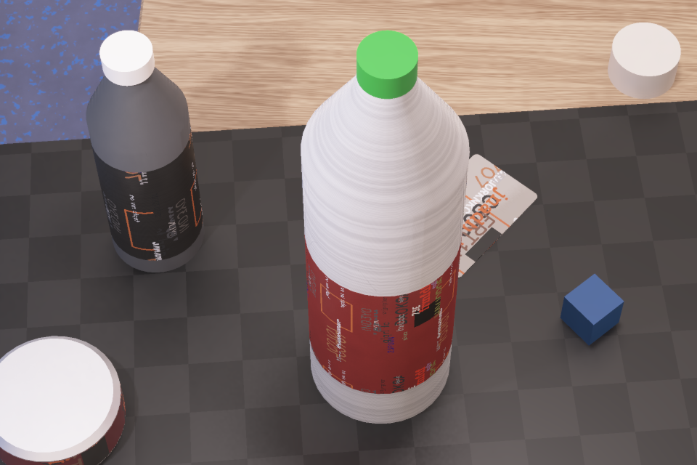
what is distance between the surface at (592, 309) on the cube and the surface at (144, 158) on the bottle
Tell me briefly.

It comes to 0.294 m.

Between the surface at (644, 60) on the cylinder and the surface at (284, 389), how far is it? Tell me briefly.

They're about 0.342 m apart.

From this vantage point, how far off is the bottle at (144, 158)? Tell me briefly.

About 1.045 m from the camera.

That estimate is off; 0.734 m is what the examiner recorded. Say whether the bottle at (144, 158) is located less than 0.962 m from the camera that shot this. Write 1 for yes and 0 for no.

1

